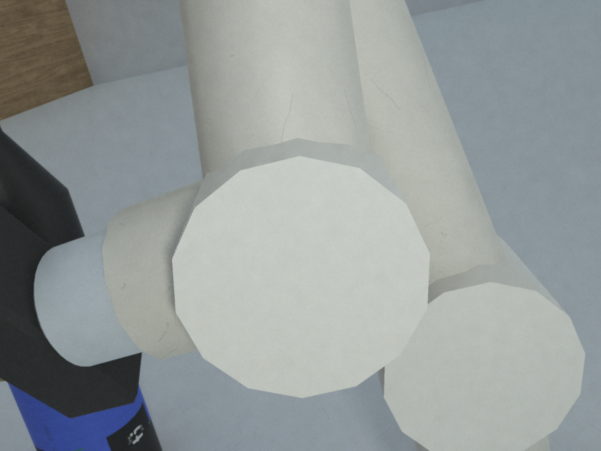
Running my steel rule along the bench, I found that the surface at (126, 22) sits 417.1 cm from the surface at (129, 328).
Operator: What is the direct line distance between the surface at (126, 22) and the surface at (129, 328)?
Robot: 417.1 cm
